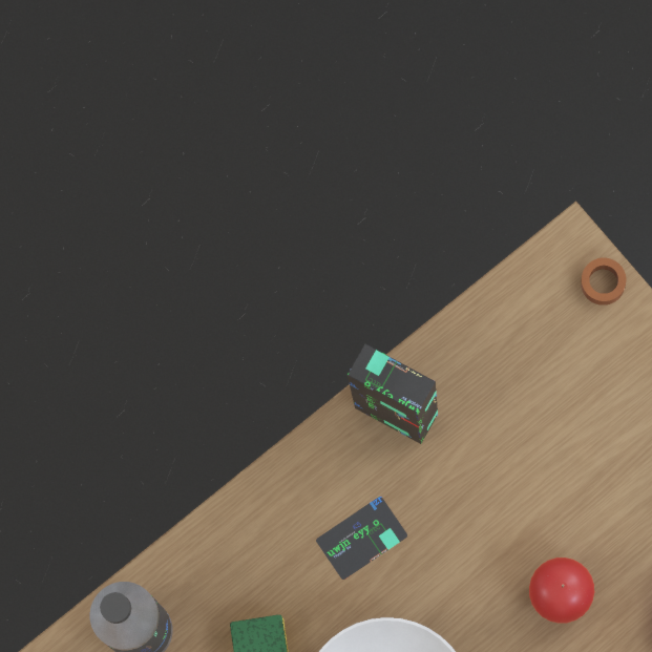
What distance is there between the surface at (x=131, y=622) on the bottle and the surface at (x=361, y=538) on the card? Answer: 0.31 m.
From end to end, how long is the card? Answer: 0.09 m.
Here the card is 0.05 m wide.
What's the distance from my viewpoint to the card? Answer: 2.83 m.
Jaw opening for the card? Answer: 0.05 m.
